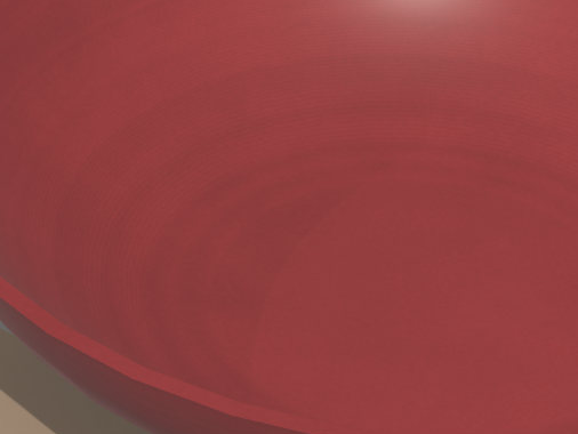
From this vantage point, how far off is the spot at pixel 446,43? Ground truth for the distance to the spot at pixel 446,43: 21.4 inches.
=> 21.4 inches
